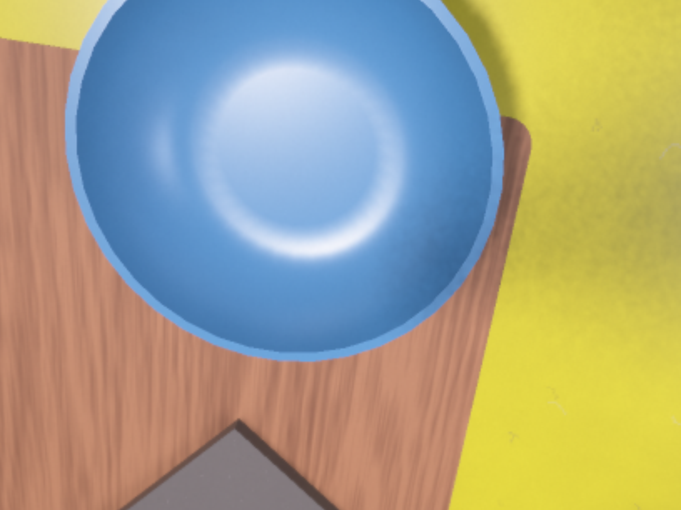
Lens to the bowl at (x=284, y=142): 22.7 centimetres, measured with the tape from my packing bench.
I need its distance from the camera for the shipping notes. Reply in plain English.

22.7 centimetres.

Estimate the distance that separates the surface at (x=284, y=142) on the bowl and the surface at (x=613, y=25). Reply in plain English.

Straight line: 9.9 centimetres.

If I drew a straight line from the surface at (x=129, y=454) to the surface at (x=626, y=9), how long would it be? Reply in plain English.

22.5 centimetres

